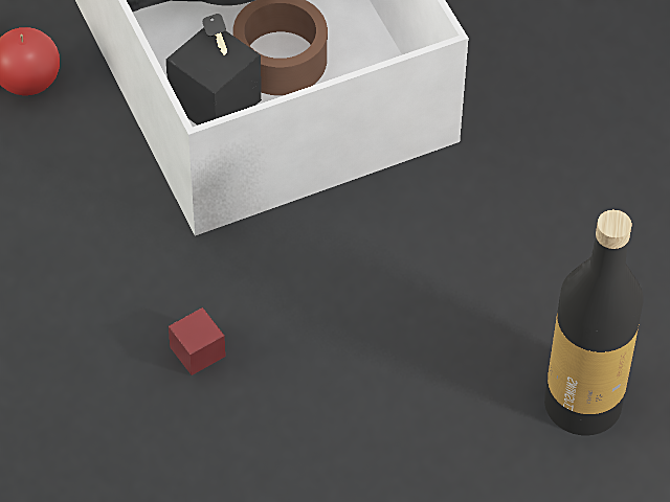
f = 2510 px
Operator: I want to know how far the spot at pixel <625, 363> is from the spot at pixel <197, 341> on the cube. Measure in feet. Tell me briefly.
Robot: Close to 1.4ft.
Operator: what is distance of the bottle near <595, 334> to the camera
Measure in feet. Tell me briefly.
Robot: Roughly 7.5ft.
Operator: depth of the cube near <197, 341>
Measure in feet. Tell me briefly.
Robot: About 8ft from the camera.
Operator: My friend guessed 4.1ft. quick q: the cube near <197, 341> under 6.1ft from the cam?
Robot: No.
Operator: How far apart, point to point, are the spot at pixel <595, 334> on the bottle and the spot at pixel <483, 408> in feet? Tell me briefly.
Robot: I'd say 0.7ft.
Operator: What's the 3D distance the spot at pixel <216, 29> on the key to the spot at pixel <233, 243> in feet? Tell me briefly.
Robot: It's about 0.7ft.
